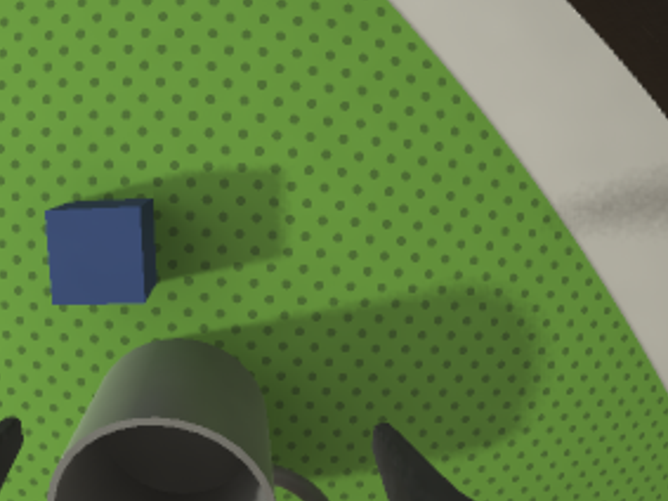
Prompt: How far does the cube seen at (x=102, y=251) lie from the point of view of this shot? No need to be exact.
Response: 10 inches

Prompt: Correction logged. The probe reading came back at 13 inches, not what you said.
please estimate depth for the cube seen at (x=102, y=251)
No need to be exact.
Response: 13 inches

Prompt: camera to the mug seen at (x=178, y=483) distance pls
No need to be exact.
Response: 16 inches

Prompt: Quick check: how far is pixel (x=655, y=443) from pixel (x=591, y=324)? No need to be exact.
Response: 5 inches

